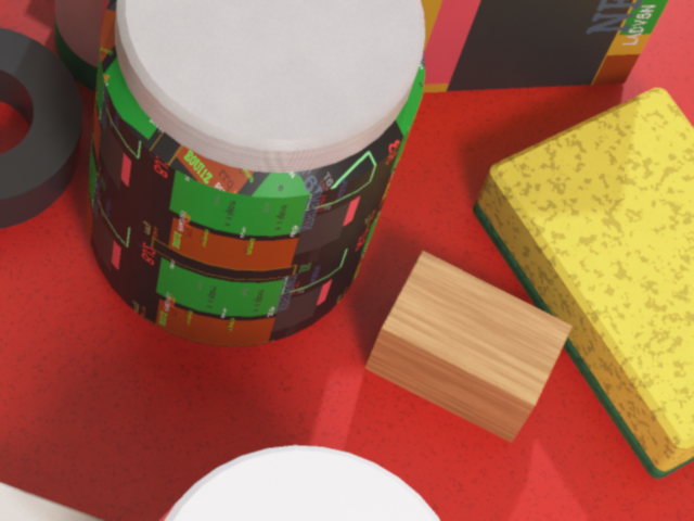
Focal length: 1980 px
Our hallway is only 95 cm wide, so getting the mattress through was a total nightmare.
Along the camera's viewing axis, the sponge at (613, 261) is 59.5 cm out.
